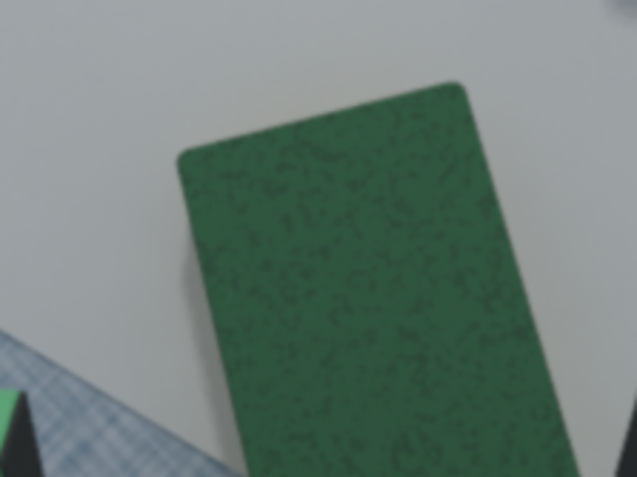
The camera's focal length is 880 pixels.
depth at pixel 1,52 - 0.22 meters
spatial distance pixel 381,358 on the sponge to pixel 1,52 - 0.12 meters
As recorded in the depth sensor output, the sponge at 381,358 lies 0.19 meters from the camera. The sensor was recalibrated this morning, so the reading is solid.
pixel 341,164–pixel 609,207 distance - 0.07 meters
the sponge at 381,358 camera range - 0.19 meters
